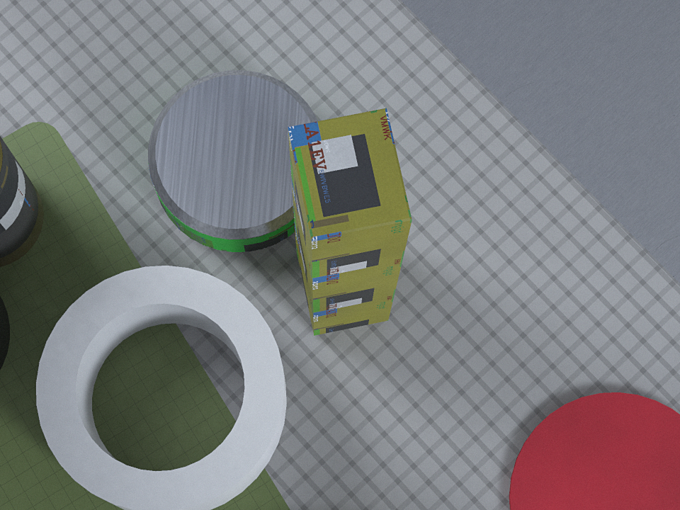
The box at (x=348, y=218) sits 531 mm from the camera.
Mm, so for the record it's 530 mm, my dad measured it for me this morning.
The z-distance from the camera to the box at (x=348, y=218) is 530 mm.
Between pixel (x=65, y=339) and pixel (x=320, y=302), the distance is 119 mm.
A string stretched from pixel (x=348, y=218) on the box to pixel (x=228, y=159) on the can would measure 182 mm.
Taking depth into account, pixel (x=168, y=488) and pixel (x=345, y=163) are 195 mm apart.
